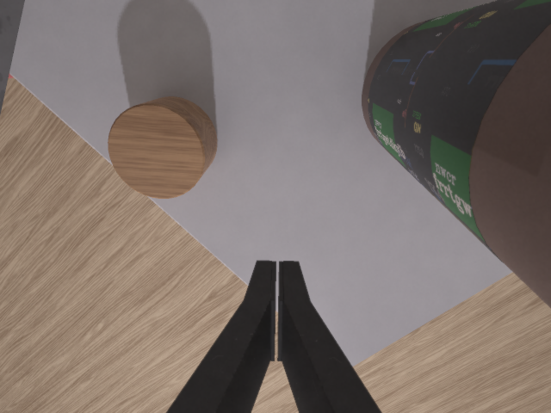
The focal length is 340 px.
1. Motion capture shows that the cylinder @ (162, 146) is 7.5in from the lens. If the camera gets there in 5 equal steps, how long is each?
1.5in.
